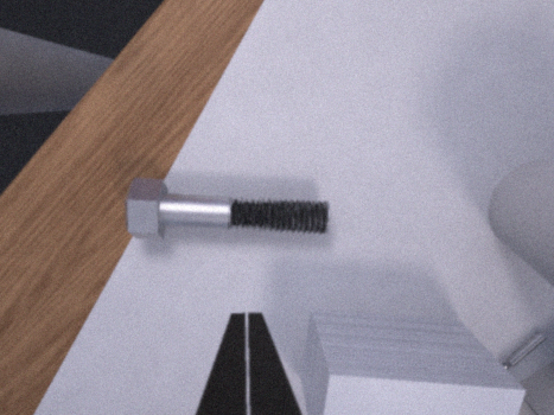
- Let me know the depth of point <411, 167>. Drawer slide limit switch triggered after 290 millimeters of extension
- roughly 259 millimeters
